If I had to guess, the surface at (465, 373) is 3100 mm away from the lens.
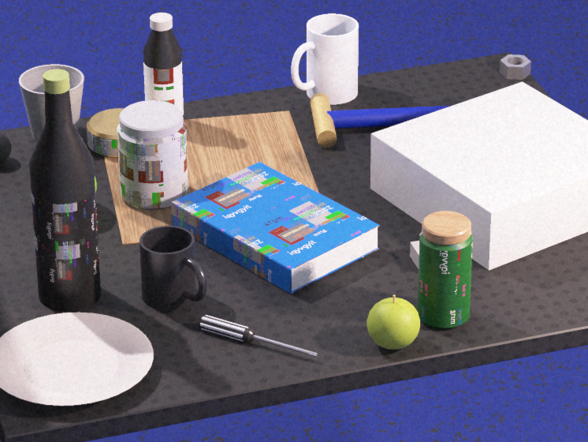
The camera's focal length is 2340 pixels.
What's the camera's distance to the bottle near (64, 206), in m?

Looks like 2.76 m.

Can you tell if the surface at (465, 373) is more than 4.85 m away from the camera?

no

